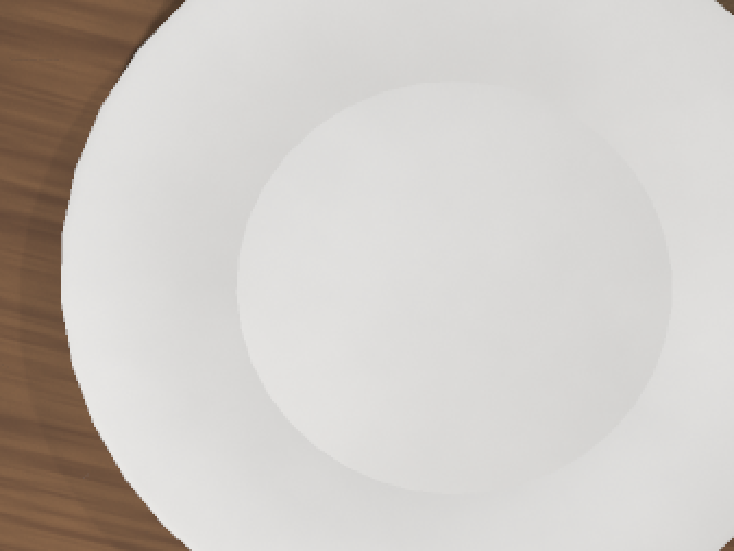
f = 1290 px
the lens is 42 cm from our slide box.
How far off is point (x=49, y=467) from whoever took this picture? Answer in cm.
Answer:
44.5 cm
